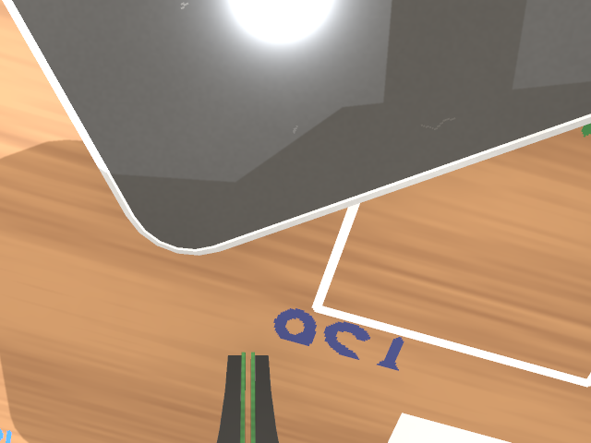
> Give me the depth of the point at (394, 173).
9.7 cm
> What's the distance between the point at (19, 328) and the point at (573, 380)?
9.2 cm
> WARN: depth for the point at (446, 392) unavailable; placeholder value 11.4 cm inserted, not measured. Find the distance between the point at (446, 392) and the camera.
12.3 cm
